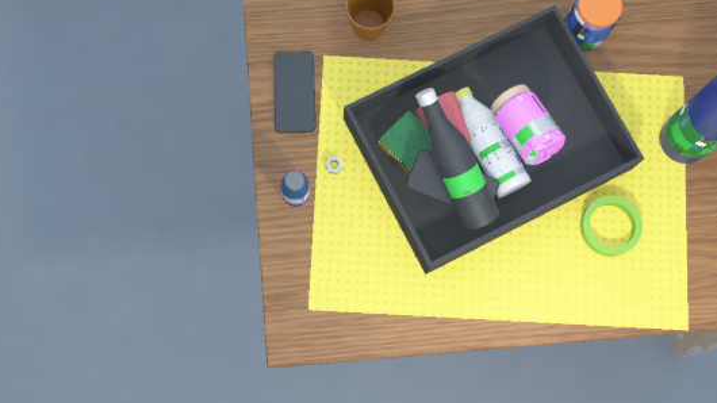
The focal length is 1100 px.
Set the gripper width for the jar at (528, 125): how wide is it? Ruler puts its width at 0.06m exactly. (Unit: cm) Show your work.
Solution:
True size ≈ 6.0 cm (your figure)
Answer: 6.0 cm
